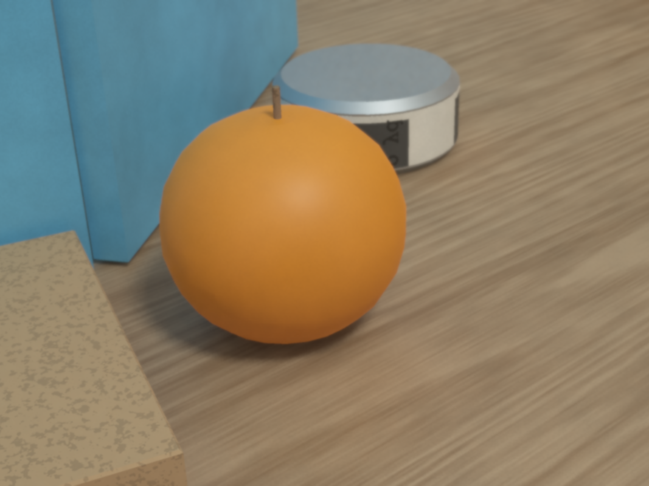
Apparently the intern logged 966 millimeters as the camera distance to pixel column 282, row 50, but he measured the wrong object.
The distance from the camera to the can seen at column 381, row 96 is 445 millimeters.
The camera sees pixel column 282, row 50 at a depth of 575 millimeters.
